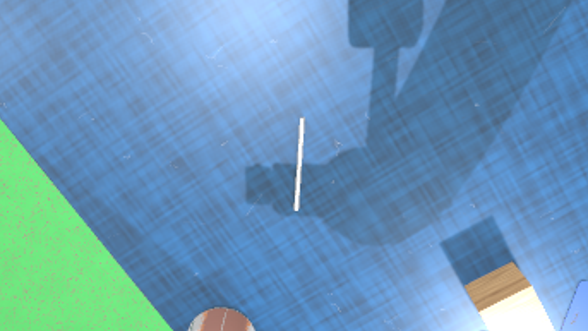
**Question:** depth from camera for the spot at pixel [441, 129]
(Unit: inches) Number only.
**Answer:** 15.8

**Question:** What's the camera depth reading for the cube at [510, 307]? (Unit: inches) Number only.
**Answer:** 15.4

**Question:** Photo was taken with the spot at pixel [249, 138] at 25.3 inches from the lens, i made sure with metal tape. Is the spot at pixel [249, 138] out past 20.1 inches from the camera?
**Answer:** yes

